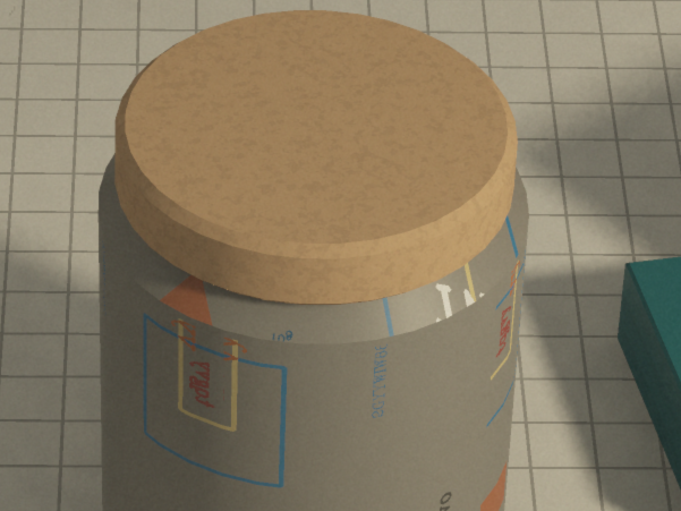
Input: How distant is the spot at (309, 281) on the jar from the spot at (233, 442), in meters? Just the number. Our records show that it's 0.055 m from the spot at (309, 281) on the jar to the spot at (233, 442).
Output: 0.055
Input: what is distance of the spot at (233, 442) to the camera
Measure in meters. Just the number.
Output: 0.901
